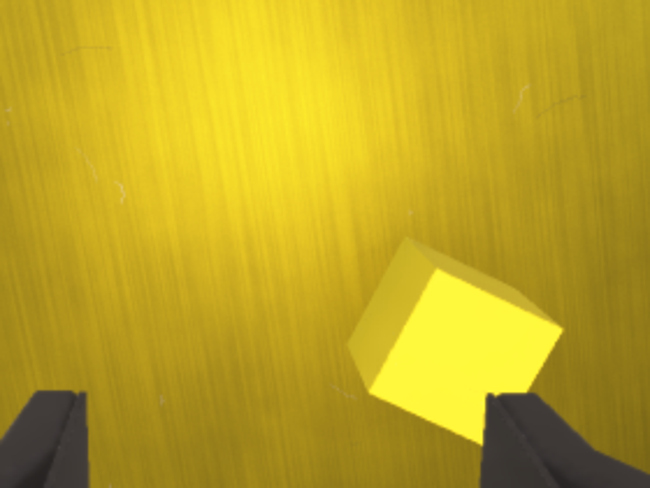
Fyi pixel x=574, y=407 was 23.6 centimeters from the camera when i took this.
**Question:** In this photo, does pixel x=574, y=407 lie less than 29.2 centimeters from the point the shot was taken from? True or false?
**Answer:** true

